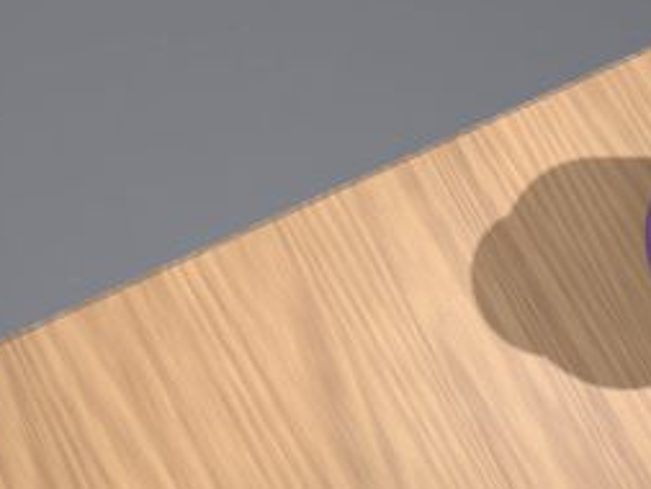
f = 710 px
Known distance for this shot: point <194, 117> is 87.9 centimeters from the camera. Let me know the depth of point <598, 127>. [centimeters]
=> Approximately 13.7 centimeters
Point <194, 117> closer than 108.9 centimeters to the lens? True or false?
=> True
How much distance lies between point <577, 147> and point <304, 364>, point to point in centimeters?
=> Approximately 6.7 centimeters
